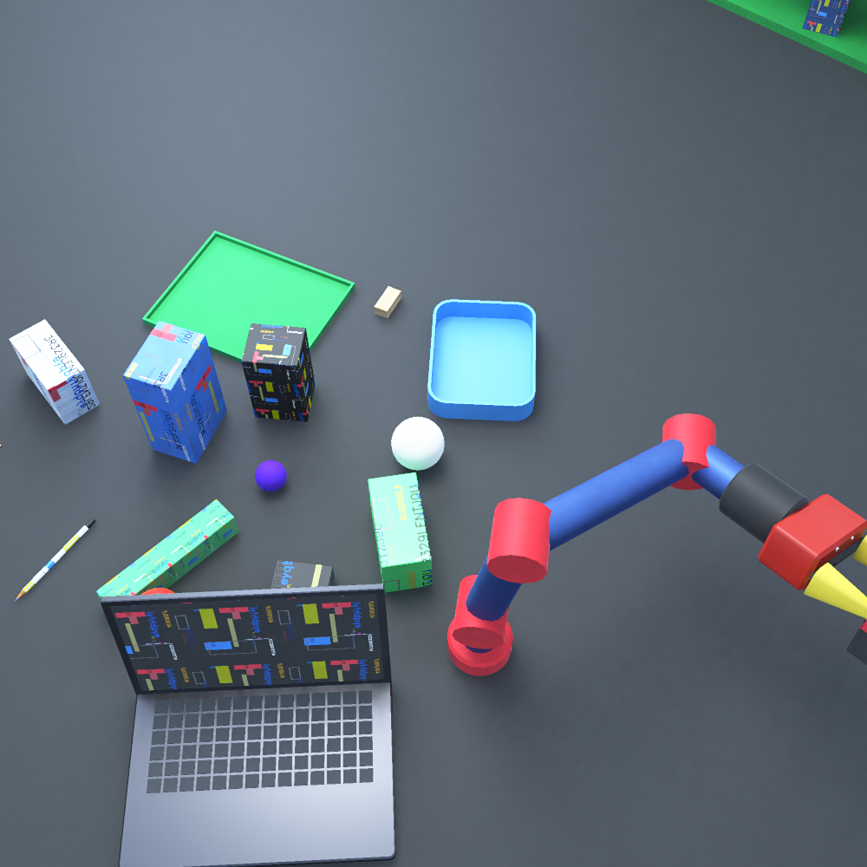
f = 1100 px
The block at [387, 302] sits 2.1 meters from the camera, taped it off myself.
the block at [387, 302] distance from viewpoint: 2.1 meters.
